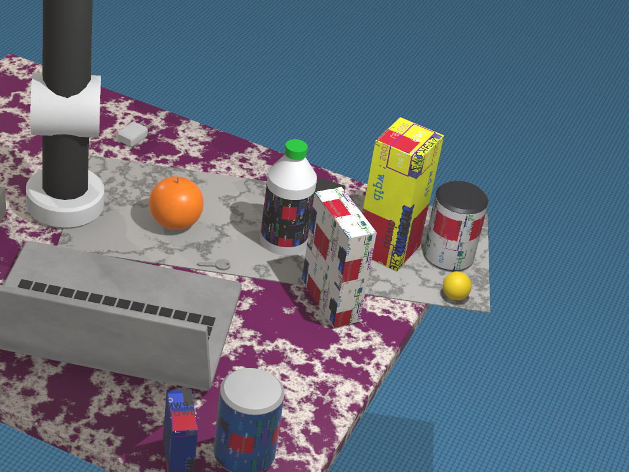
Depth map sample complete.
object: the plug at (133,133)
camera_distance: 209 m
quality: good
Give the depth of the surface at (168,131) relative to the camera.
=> 214 cm
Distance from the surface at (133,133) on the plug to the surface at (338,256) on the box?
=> 48 cm
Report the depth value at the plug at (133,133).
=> 209 m can't be right. It looks like about 209 cm.
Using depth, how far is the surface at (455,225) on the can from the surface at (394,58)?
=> 216 cm
